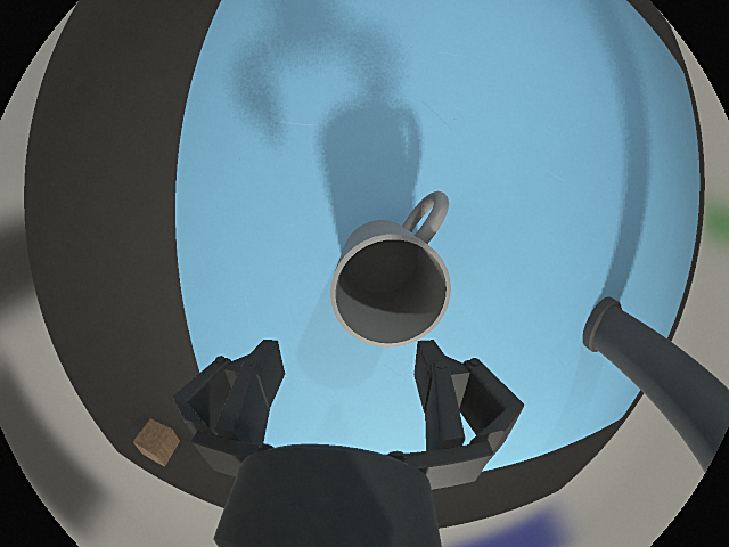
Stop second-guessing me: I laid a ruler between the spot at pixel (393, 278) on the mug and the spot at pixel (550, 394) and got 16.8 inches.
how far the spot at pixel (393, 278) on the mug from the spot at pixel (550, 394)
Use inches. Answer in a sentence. I'll go with the given 16.8 inches.
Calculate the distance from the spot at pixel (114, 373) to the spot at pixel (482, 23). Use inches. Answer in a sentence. I get 139.4 inches.
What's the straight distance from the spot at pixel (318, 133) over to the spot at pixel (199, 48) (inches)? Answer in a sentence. I get 64.5 inches.
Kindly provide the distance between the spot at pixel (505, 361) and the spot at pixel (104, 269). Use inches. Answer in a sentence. I get 98.5 inches.
